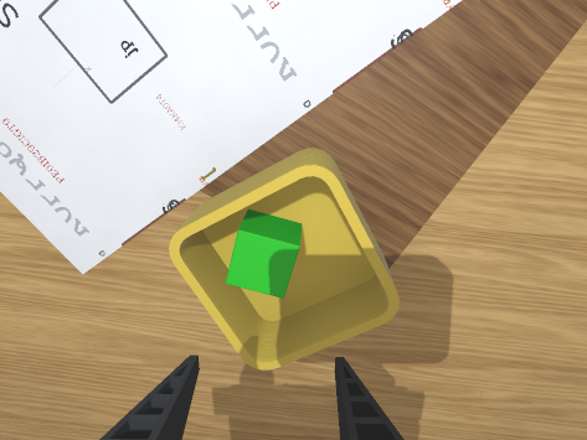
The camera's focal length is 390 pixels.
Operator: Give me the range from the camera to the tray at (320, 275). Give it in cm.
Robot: 25.9
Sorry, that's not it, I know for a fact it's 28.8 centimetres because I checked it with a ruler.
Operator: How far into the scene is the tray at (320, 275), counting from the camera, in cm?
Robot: 28.8
